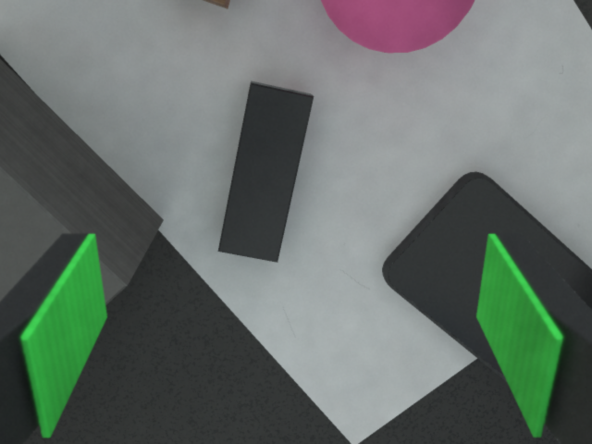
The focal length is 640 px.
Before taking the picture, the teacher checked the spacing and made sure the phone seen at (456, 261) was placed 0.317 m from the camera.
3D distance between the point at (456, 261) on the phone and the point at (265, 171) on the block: 0.107 m
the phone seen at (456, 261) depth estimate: 0.317 m
